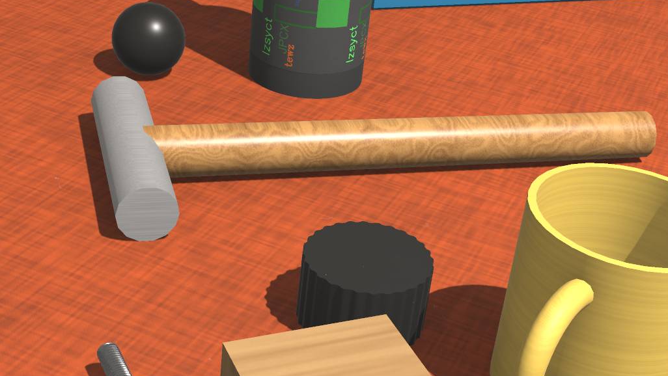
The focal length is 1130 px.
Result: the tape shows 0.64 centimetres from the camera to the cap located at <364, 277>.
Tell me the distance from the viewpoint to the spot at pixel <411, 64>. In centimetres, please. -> 68.3 centimetres
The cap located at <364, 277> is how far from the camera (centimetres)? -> It looks closer to 42.6 centimetres, so I'd double-check that 0.64 centimetres.
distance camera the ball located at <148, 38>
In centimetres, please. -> 60.5 centimetres
